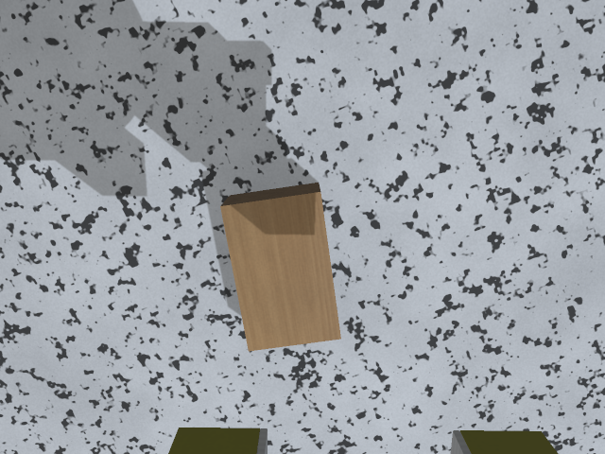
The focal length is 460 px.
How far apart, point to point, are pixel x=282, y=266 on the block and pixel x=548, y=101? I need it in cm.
About 10.1 cm.
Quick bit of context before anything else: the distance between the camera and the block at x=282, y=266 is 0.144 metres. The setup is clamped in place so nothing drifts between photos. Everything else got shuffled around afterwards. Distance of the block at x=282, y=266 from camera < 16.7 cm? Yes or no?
yes
